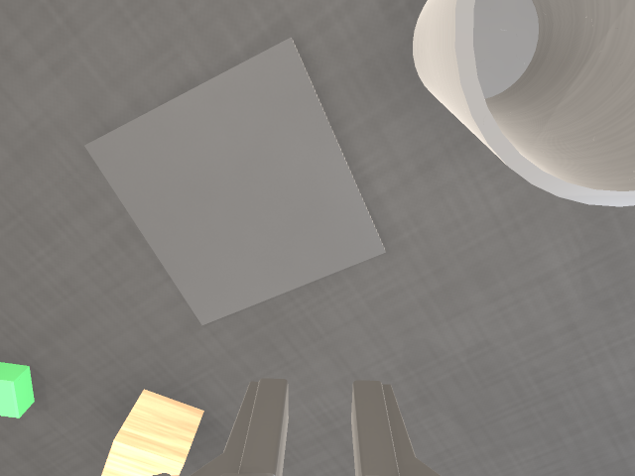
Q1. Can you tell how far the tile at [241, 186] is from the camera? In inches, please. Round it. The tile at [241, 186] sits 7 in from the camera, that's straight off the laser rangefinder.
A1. 7 in.

